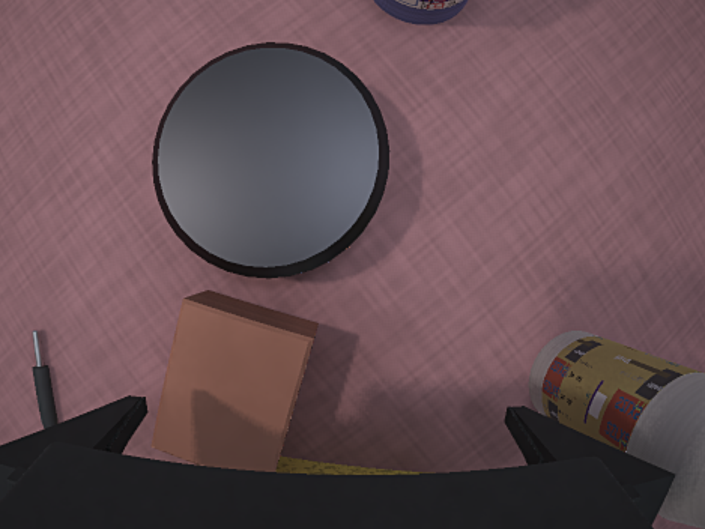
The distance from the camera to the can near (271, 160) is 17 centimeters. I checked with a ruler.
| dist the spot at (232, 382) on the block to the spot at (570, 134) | 19.4 centimeters |
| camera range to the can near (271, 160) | 17 centimeters |
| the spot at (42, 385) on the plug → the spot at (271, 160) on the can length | 17 centimeters |
